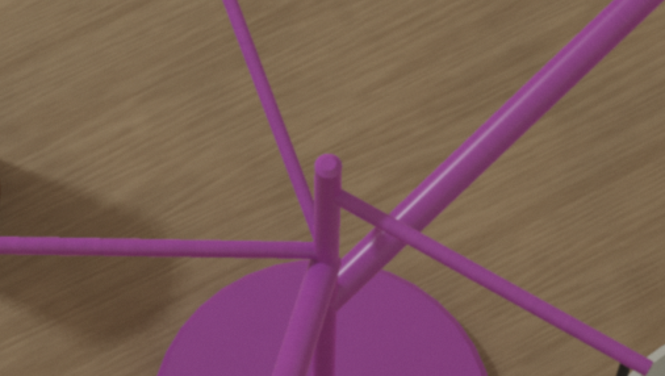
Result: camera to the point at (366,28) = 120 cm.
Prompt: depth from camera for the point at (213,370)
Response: 111.5 cm

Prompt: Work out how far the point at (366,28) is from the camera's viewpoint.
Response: 120 cm

